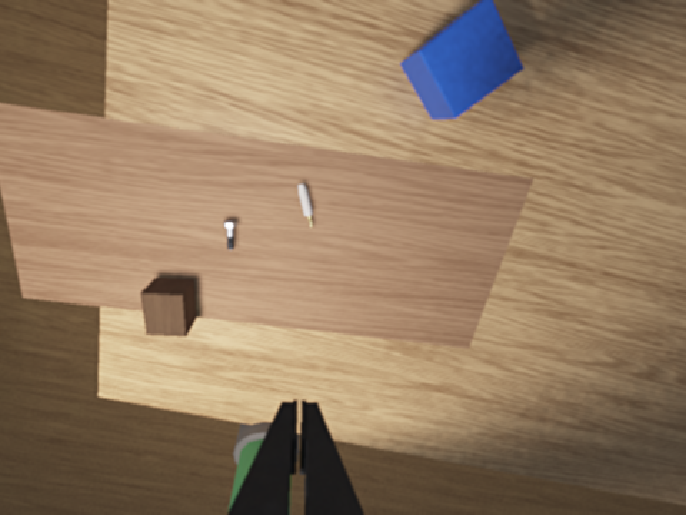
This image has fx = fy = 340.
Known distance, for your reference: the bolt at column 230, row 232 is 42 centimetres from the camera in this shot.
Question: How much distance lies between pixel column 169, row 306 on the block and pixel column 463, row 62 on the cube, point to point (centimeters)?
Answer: 42.3

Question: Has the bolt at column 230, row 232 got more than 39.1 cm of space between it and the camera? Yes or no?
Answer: Yes

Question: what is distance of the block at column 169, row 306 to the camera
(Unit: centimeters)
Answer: 41

